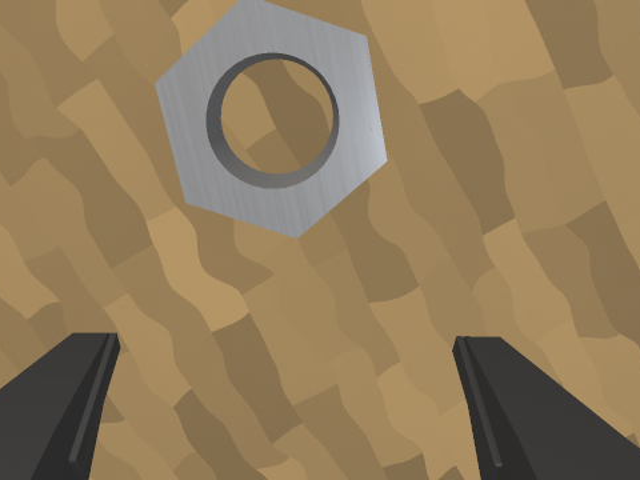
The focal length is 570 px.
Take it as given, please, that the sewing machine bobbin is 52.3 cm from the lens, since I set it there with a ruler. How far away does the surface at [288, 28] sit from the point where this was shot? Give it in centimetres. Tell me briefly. Relative to the camera, the surface at [288, 28] sits at a depth of 9.9 cm.
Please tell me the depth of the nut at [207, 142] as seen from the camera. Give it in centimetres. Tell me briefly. The nut at [207, 142] is at a depth of 10.3 cm.
